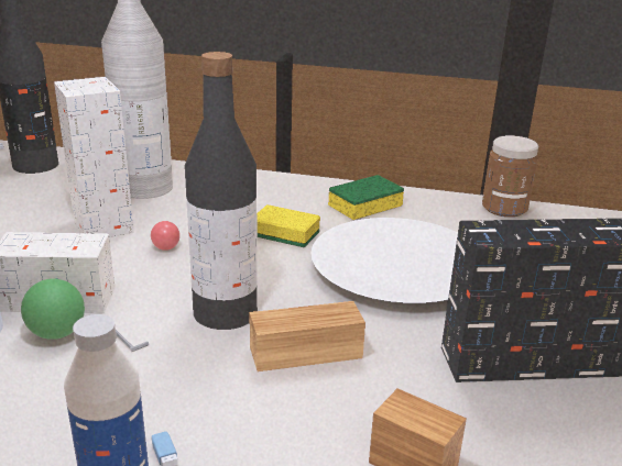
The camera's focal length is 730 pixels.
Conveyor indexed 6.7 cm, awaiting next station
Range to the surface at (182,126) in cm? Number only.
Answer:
418.9
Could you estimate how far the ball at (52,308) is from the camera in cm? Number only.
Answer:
76.6
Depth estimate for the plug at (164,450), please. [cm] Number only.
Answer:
63.9
